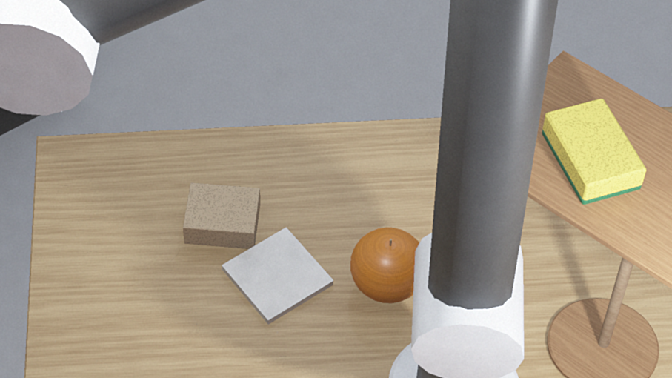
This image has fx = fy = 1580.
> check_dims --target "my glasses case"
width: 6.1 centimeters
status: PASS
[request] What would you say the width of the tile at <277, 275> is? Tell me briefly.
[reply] roughly 9 centimeters
